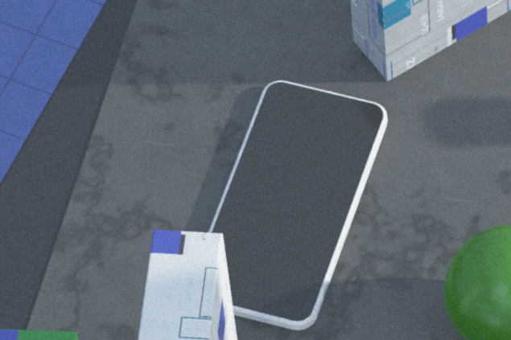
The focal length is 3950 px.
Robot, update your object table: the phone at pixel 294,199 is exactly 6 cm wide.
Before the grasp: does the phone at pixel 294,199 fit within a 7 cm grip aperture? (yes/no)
yes
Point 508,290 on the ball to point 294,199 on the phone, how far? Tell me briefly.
Straight line: 13 cm.
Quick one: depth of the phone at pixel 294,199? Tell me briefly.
Depth: 179 cm.
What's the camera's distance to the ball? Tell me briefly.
171 cm.
